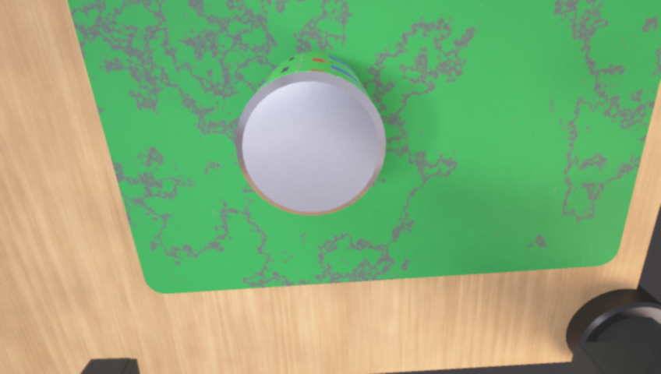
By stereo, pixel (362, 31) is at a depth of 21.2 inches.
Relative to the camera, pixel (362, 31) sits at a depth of 21.2 inches.
